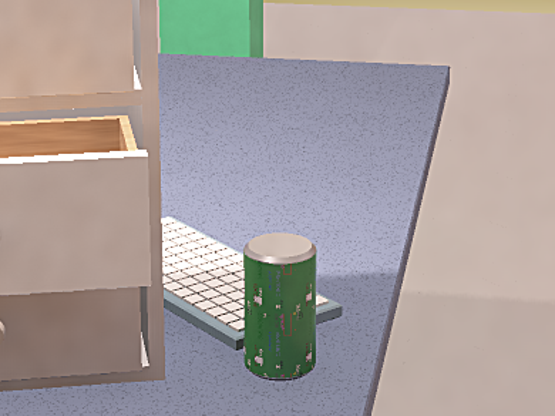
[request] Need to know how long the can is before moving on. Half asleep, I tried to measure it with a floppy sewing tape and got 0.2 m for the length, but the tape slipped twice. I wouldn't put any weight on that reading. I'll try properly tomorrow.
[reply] 0.13 m
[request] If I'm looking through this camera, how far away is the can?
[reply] 1.57 m
